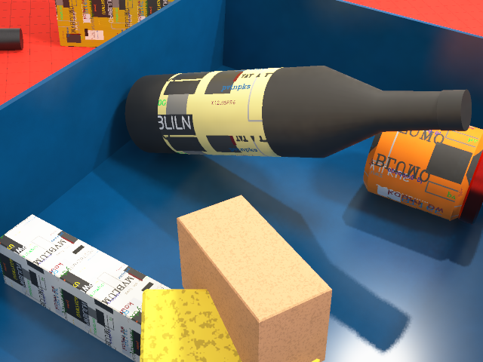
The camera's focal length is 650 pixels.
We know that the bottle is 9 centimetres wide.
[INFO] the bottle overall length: 37.6 centimetres
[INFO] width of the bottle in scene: 9 centimetres
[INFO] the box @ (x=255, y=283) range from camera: 43.8 centimetres
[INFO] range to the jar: 67.4 centimetres
